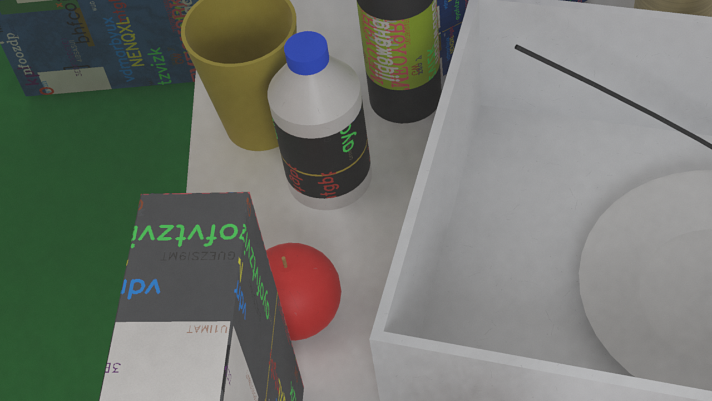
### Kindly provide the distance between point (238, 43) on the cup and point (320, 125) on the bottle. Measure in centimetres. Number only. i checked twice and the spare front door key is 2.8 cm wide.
15

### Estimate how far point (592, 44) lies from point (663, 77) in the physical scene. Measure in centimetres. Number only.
6

